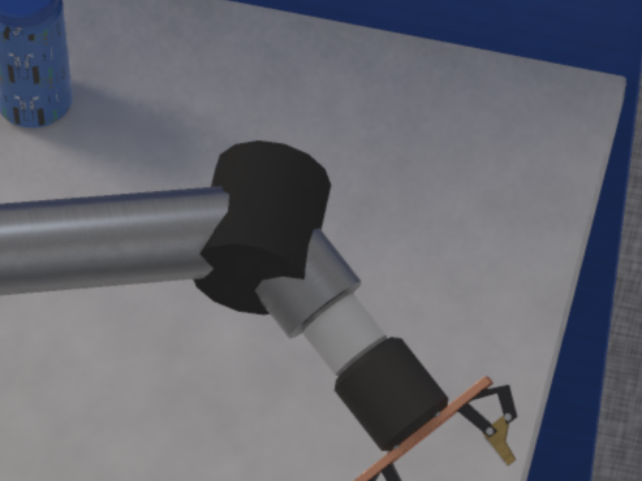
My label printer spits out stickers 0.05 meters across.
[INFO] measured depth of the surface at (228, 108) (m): 2.68
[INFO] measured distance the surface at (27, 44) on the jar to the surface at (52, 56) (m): 0.03
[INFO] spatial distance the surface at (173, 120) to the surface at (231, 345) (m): 0.23
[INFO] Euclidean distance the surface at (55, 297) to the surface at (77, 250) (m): 0.47
